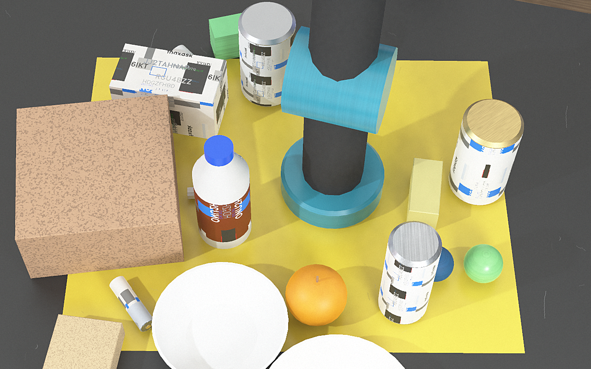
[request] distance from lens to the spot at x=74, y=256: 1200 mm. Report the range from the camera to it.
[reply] 1200 mm
